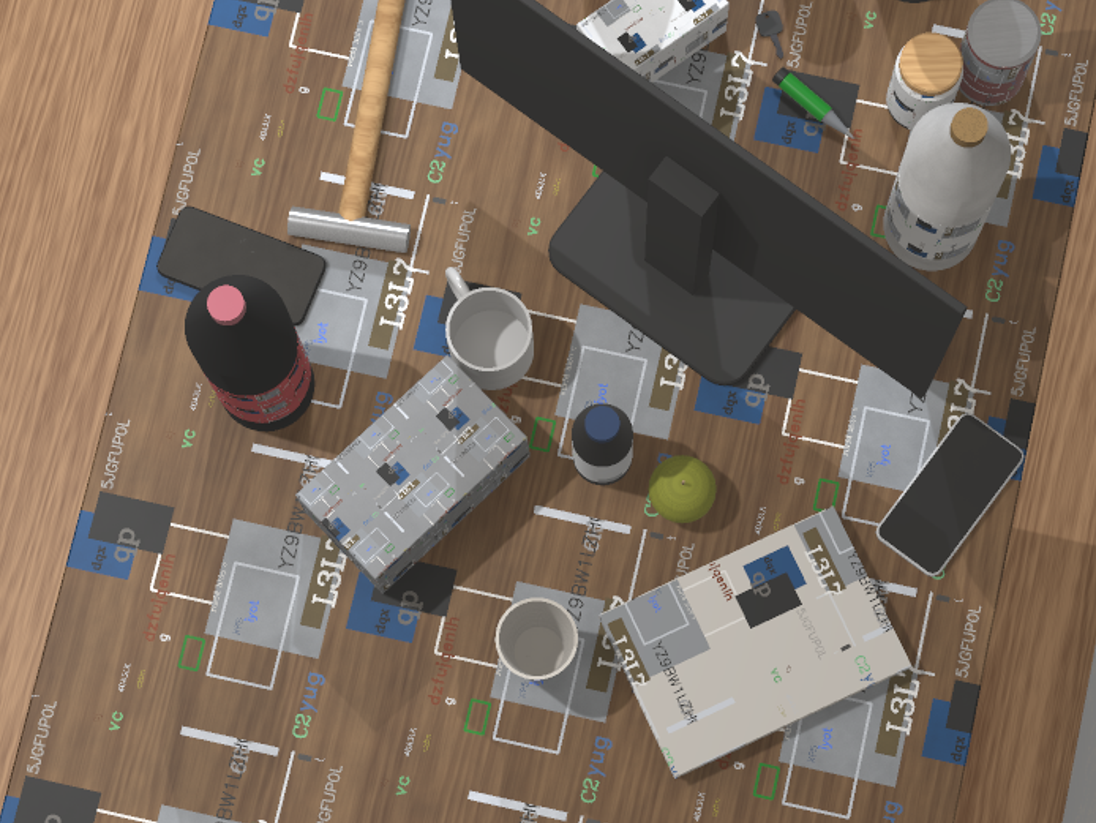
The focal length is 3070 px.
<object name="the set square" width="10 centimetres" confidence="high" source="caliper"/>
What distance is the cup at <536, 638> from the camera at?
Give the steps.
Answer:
Real span ~ 7.1 cm
Opposite edges: (496, 638), (577, 638)
Span in pixels = 577 - 496 = 81 px
Depth = focal length * real span / span in pixels = 3070 * 7.1 / 81 = 269.1 cm
